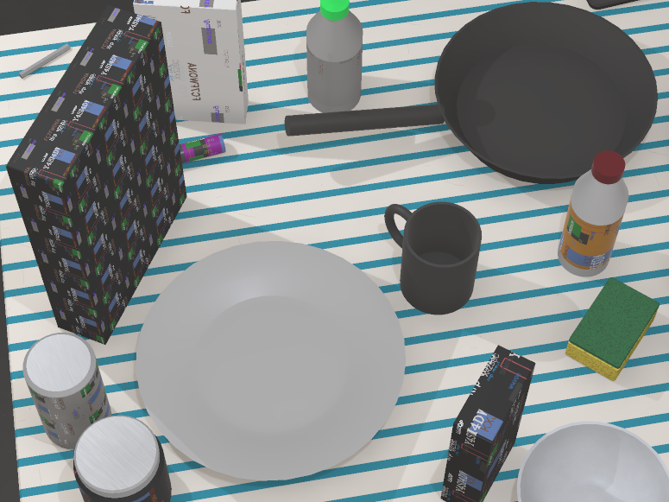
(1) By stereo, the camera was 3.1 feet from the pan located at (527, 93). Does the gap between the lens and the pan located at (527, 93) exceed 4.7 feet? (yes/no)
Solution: No
